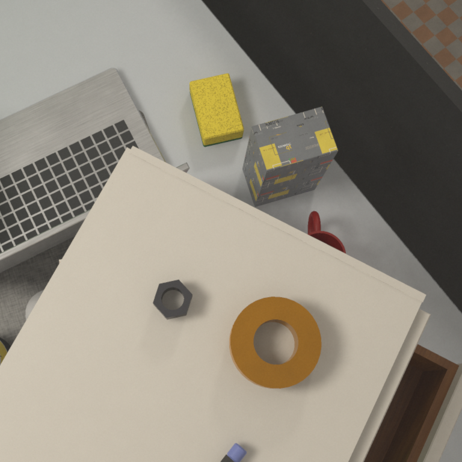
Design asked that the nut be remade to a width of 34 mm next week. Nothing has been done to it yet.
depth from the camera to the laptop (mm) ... 1045
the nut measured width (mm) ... 26
